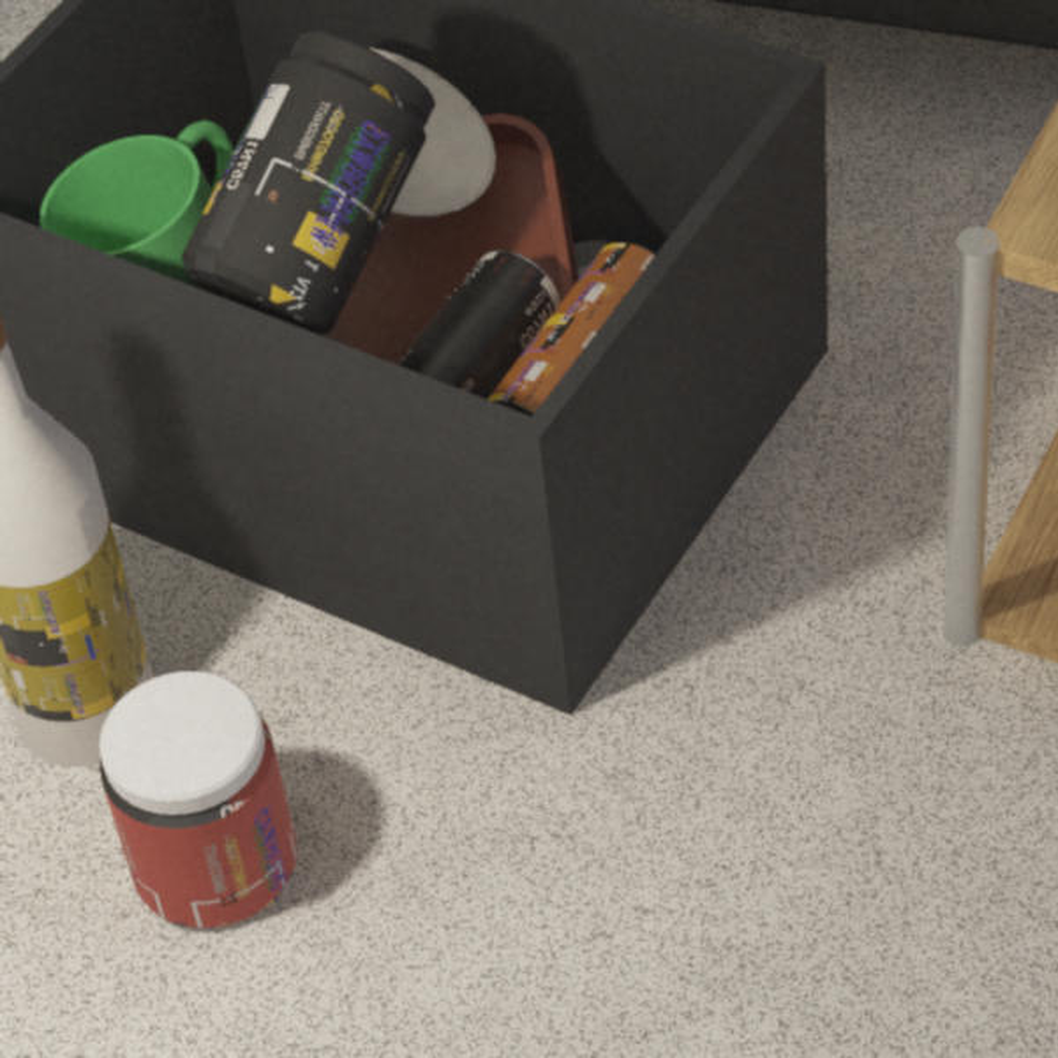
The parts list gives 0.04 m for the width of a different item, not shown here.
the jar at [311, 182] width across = 0.08 m
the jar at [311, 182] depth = 1.59 m
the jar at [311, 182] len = 0.15 m
